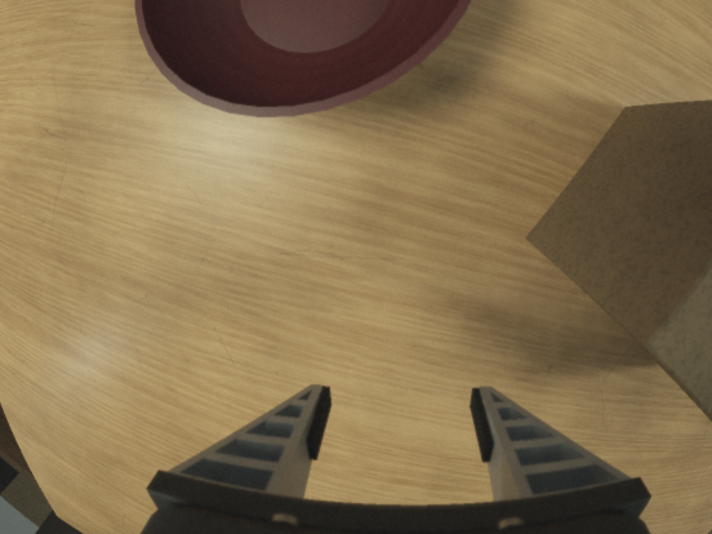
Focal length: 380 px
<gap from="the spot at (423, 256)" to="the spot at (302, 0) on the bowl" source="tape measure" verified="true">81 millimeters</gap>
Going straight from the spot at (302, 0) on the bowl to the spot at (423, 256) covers 81 millimeters.
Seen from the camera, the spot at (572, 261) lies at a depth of 73 millimeters.
